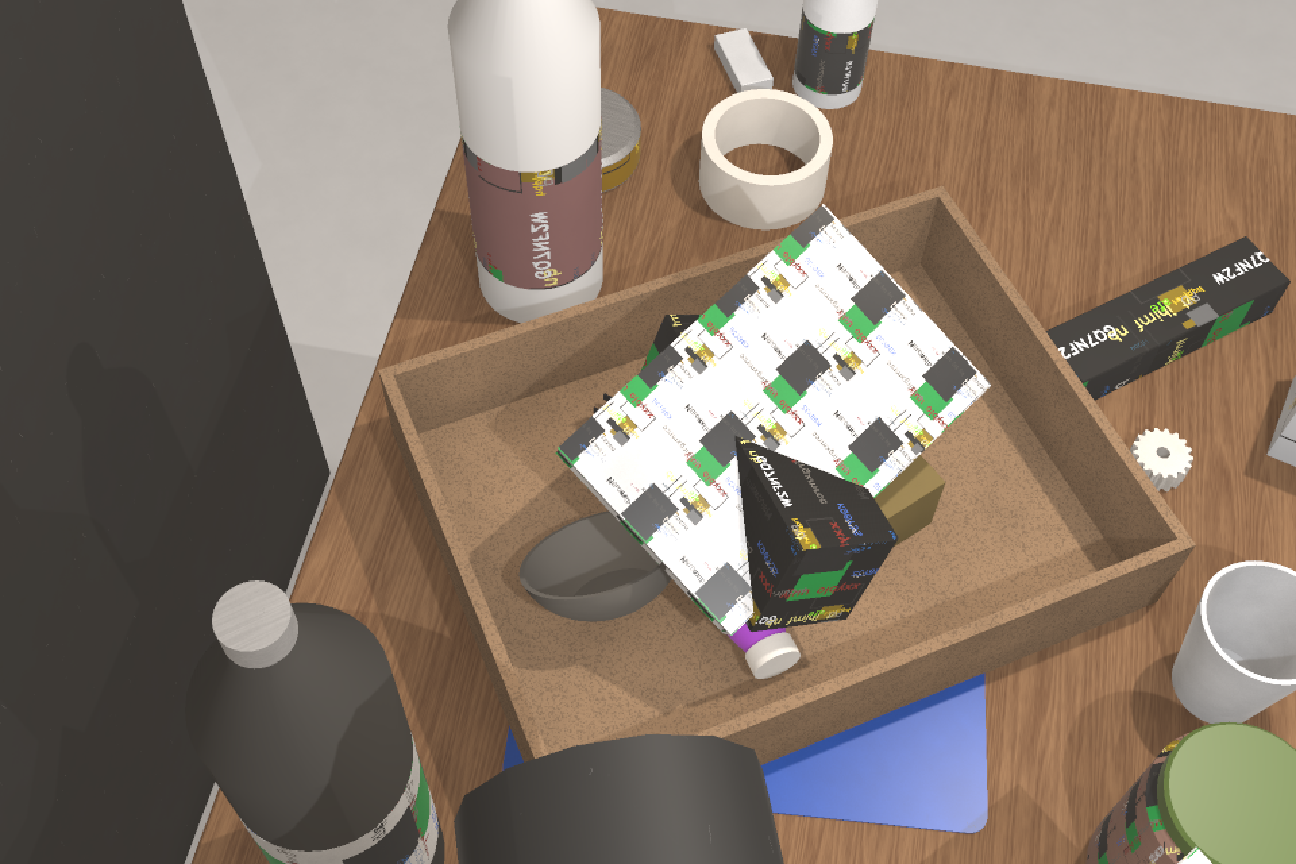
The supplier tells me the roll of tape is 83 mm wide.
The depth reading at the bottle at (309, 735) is 551 mm.
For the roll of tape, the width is 83 mm.
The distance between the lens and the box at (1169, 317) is 913 mm.
